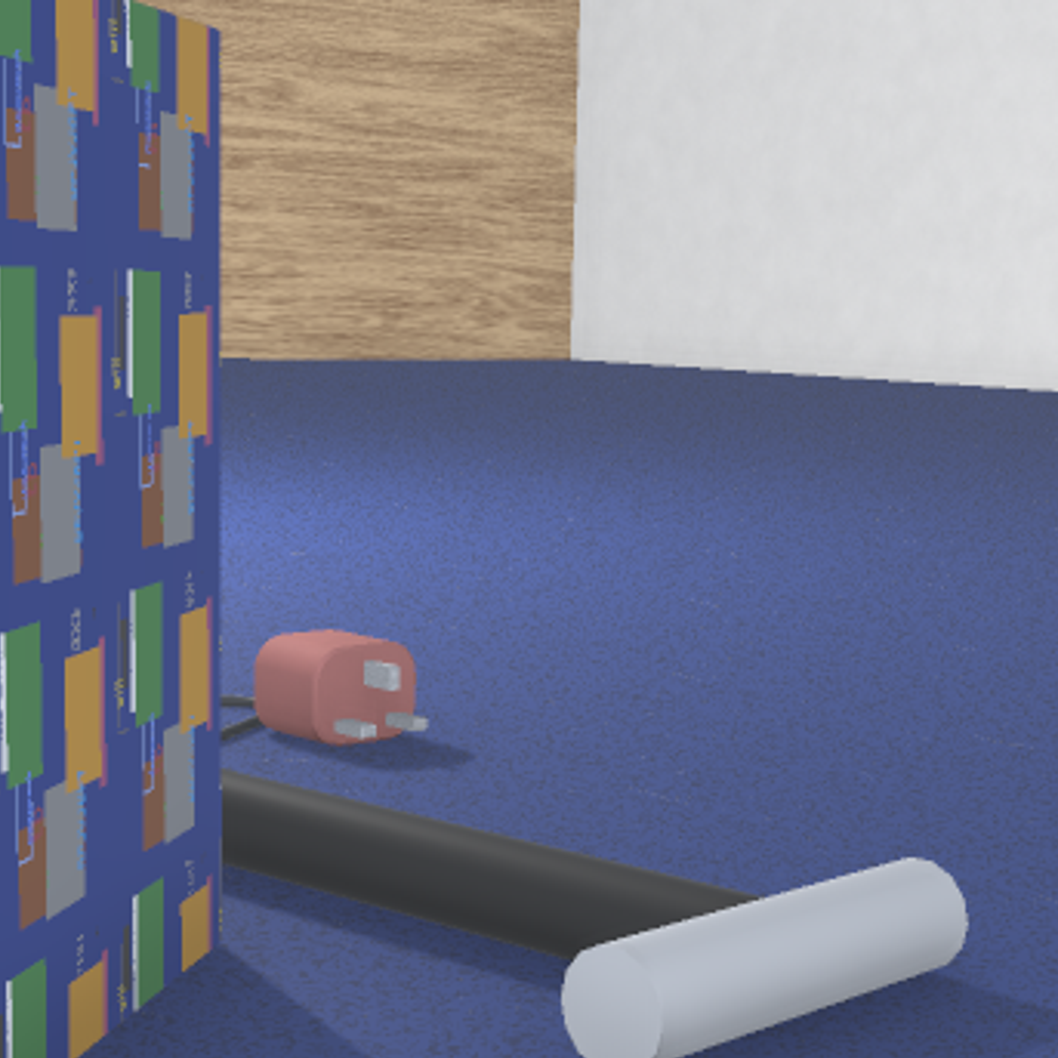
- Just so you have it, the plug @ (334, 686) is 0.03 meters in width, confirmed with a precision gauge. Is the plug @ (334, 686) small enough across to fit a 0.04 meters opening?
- yep
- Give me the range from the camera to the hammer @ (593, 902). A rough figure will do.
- 0.43 meters from the camera.
